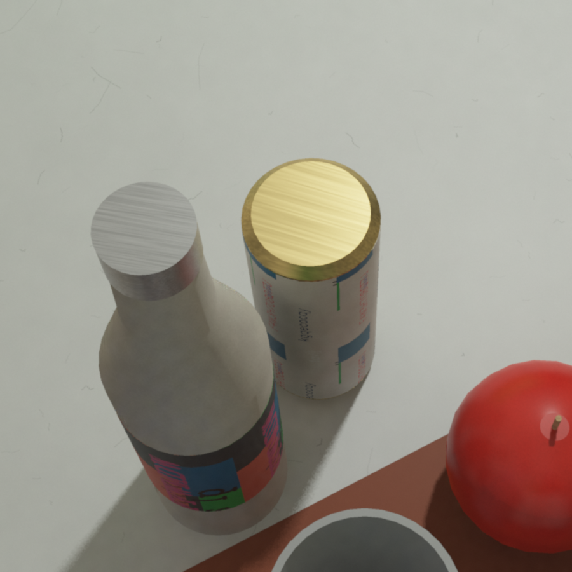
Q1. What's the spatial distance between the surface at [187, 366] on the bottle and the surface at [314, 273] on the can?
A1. 7.6 cm.

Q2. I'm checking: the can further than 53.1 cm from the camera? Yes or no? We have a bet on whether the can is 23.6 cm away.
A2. No.

